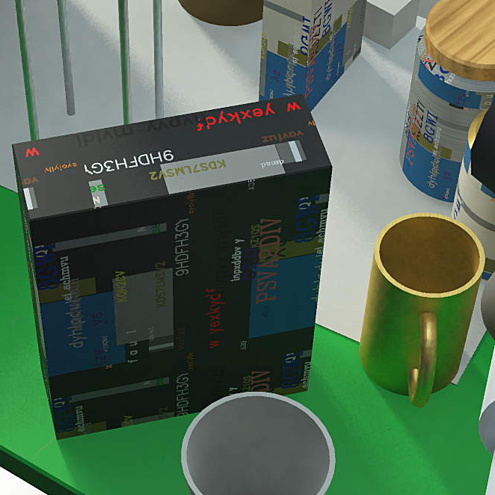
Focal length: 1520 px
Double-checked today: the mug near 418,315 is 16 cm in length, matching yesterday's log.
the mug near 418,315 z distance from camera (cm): 120.4
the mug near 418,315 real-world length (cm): 16
